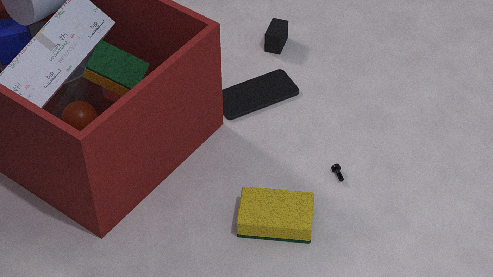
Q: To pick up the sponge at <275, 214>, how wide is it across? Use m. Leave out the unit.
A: 0.08
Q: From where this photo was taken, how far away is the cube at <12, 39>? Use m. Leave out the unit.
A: 1.4
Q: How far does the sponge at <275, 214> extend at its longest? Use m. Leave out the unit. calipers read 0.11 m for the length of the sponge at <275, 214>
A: 0.11
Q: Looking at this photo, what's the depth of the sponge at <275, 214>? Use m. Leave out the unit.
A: 1.28
